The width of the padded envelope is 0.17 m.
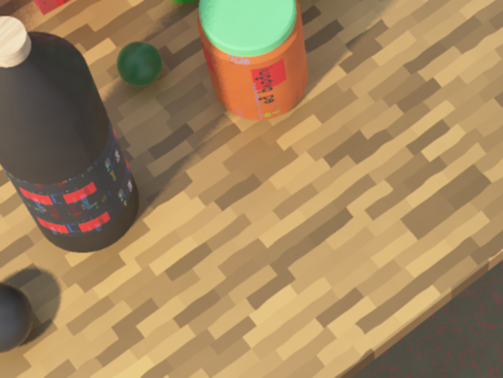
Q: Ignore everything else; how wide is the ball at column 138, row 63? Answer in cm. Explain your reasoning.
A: Distance ≈ 133.4 cm
Endpoints: (116, 63), (161, 63)
Size in the image = 161 - 116 = 45 px
Focal length ≈ 1550 px
Real size = distance × size in the image / focal length = 133.4 × 45 / 1550 = 3.9 cm
